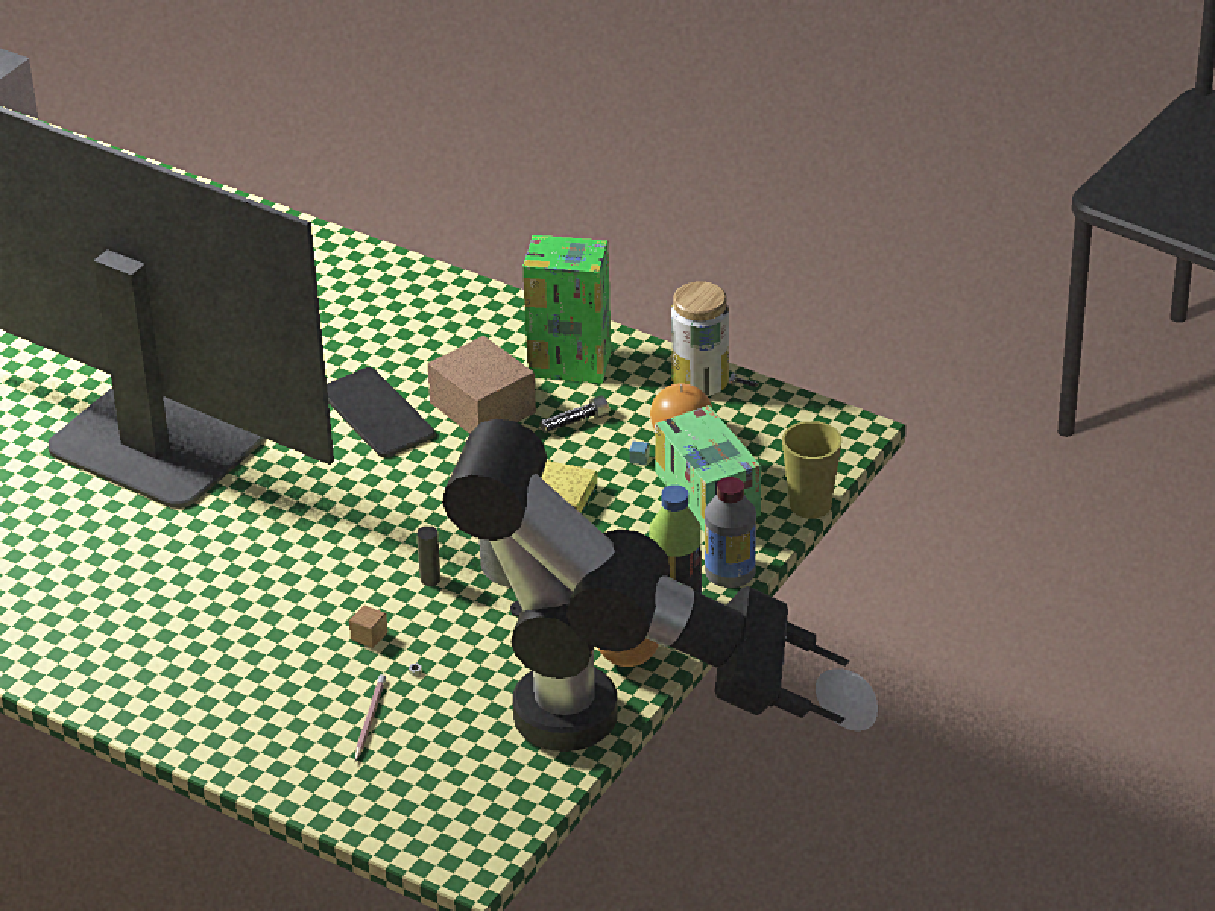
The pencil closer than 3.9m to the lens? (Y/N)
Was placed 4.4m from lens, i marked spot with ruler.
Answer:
N
